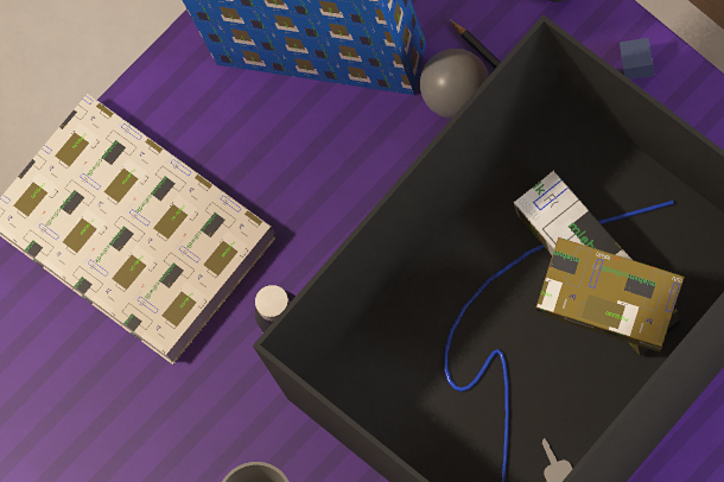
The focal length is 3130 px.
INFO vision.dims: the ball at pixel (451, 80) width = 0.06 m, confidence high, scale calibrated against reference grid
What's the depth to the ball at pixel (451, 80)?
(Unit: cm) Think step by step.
Real size = 6.0 cm (given)
Edges: (427, 104), (471, 53)
Apparent size = sqrt((471 - 427)^2 + (104 - 53)^2) = 67 px
Distance = focal length * real size / apparent size = 3130 * 6.0 / 67 = 280.3 cm
